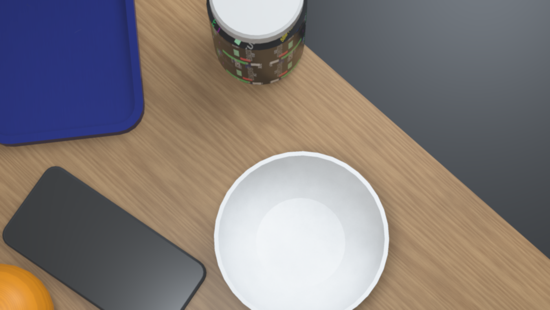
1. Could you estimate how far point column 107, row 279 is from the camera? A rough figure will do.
85 cm
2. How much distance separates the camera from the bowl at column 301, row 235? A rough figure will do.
86 cm
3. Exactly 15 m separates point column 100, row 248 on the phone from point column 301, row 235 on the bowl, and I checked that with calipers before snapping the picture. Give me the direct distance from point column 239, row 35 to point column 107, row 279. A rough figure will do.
22 cm
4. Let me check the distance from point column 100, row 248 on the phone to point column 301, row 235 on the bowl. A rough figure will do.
I think there's been a mix-up: it looks like 15 cm, not 15 m.
